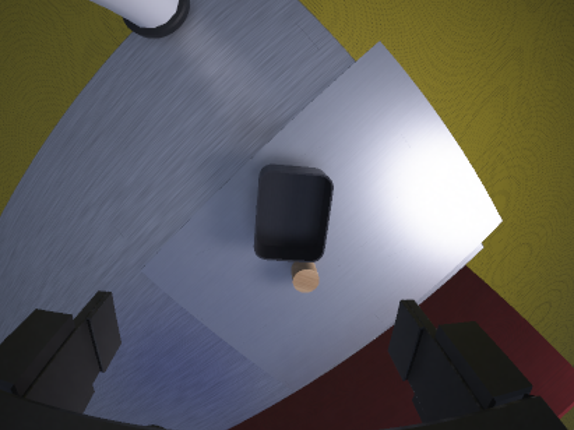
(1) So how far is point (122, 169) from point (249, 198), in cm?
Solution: 18.5
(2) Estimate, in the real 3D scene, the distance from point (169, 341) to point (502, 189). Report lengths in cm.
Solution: 152.3
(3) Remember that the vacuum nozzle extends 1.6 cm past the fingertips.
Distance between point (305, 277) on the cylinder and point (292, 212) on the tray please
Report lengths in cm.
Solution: 8.9
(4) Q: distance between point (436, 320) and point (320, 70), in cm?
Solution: 65
